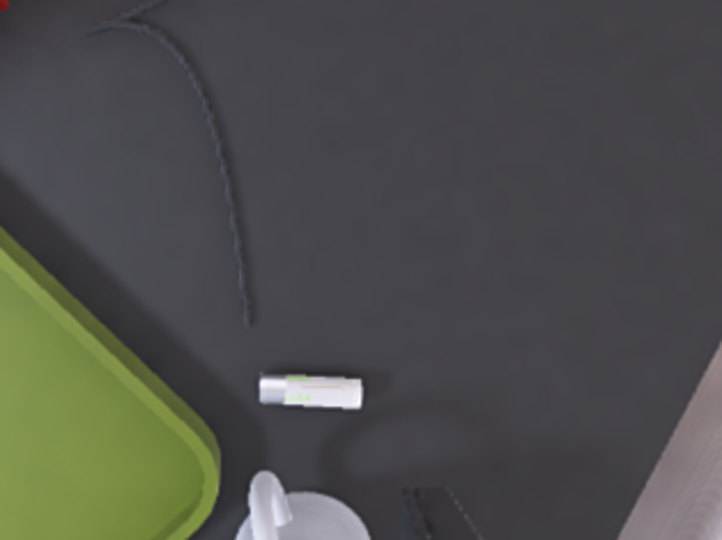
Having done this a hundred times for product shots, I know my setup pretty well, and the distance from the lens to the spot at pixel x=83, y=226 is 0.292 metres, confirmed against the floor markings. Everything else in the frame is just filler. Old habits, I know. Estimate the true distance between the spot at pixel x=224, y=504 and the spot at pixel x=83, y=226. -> 0.138 metres
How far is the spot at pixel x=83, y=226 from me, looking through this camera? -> 0.292 metres
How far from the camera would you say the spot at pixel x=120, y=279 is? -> 0.298 metres
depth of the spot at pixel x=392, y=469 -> 0.327 metres
